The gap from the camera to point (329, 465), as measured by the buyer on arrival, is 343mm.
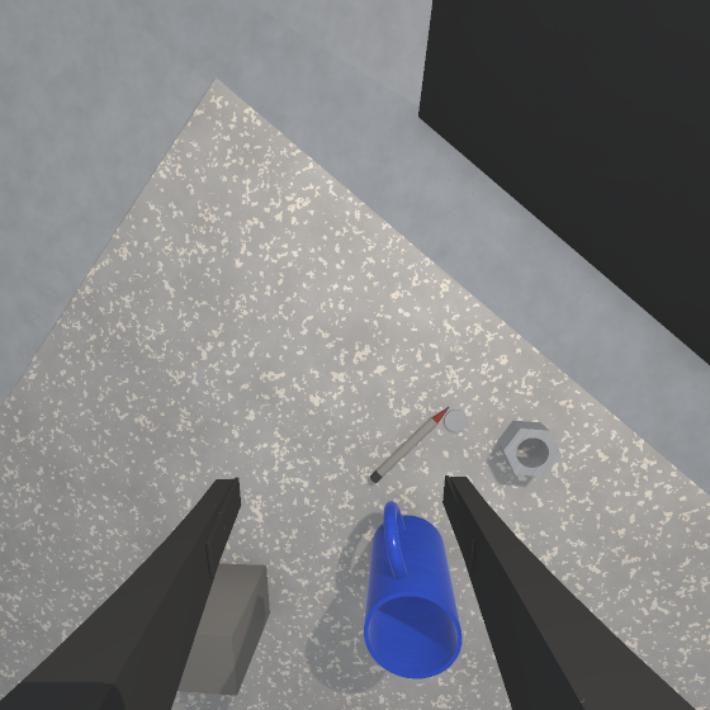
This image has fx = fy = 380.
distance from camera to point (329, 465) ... 343mm
